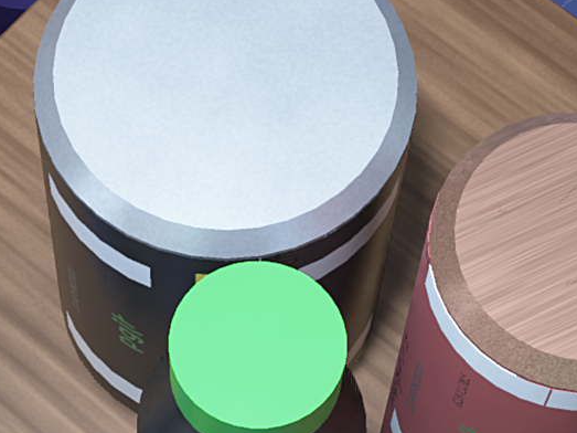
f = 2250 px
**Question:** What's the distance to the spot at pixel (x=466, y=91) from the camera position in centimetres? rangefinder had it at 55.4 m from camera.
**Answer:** 55.4 m can't be right. It looks like about 55.4 cm.

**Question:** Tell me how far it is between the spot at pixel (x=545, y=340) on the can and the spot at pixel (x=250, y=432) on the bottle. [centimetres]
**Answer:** About 5.2 cm.

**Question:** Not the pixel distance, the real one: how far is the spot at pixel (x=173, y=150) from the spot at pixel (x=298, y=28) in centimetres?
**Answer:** About 3.6 cm.

